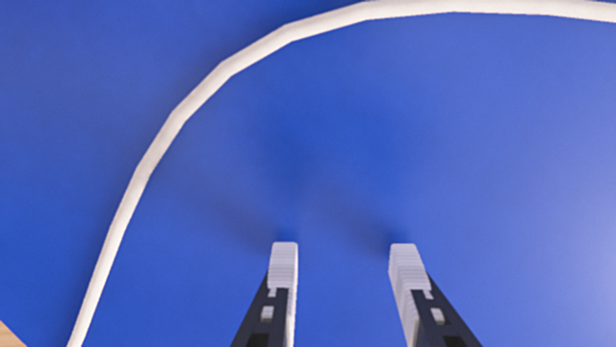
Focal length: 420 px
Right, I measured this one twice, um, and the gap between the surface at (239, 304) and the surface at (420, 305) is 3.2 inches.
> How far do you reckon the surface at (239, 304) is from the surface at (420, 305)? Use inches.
3.2 inches.
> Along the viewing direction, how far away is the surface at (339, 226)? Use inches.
6.2 inches.
